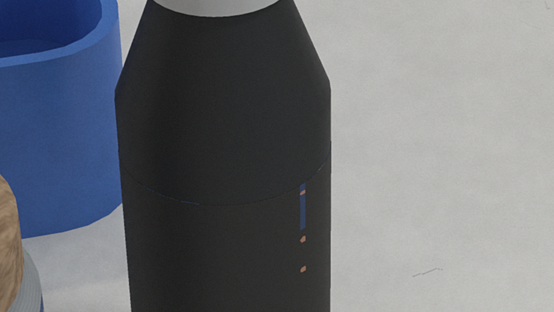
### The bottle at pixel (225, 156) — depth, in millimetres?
340 mm.

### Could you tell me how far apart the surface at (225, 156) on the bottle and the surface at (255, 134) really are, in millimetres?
7 mm.

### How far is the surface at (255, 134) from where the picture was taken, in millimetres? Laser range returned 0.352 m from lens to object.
352 mm.

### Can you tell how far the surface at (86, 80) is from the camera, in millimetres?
461 mm.

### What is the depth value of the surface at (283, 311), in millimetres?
381 mm.

